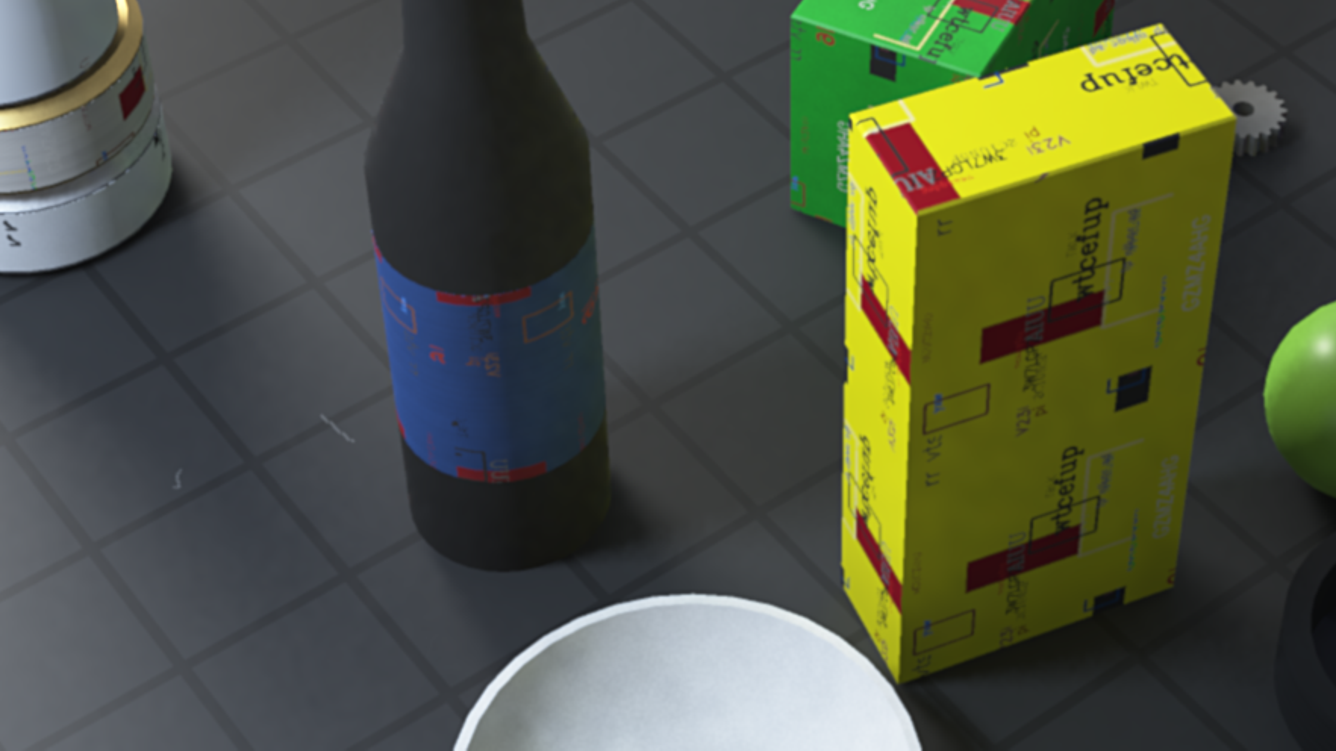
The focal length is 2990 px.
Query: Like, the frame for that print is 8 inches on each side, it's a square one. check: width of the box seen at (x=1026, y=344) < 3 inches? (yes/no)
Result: No
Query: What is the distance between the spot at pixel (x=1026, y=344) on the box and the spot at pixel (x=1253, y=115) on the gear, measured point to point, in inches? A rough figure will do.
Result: 10 inches
